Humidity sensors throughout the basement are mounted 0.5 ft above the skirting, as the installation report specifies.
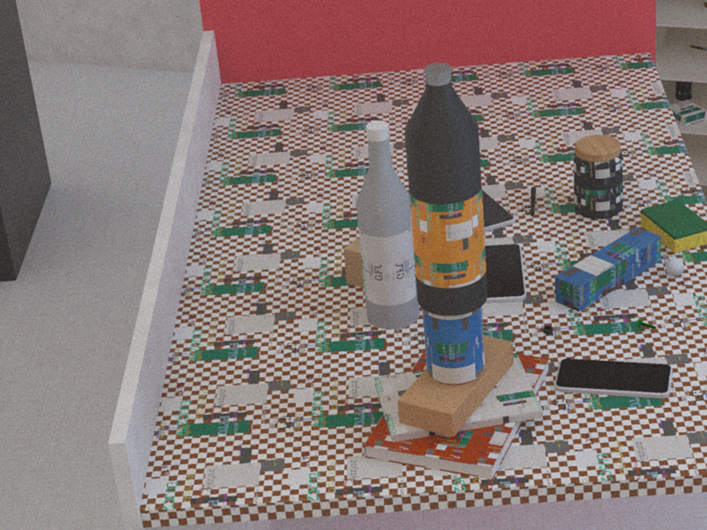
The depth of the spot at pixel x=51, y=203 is 16 ft.
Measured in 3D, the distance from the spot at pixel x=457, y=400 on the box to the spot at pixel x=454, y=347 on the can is 0.2 ft.
